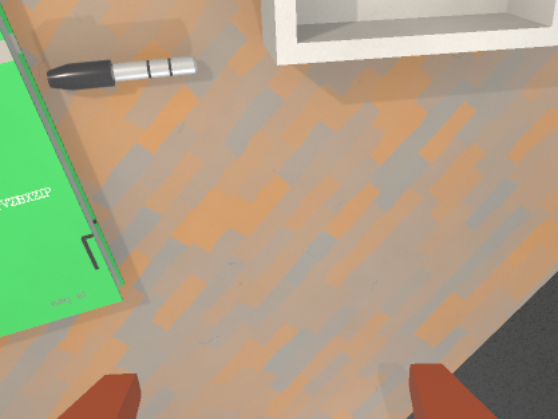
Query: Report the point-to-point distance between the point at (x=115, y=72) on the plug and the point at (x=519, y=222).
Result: around 7.7 in
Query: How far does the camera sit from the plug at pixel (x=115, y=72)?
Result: around 8.1 in
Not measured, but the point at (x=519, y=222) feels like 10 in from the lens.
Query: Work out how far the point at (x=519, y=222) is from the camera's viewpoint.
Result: around 10.9 in
